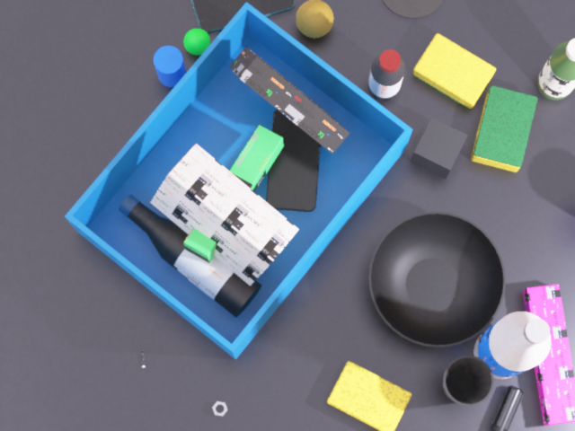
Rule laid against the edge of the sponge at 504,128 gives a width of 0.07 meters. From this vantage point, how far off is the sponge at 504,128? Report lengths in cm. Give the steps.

True span = 7.0 cm (given)
Edge pixels: (480, 122), (528, 134)
Span in pixels = sqrt((528 - 480)^2 + (134 - 122)^2) = 49 px
Focal length: about 1360 px
Distance from the camera = focal length * true span / span in pixels = 1360 * 7.0 / 49 = 194.3 cm
